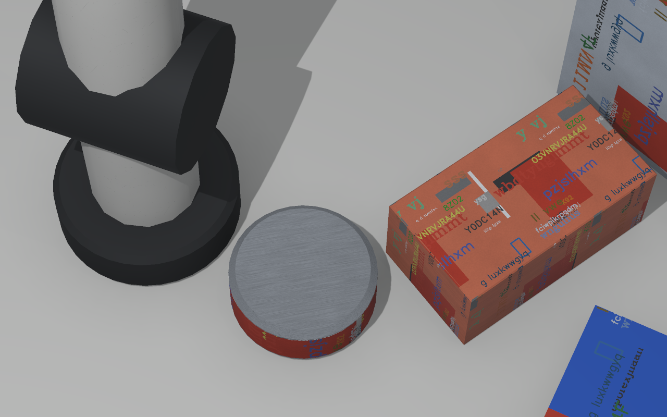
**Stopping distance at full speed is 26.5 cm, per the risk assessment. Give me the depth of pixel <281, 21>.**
~116 cm

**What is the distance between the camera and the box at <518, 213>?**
~103 cm

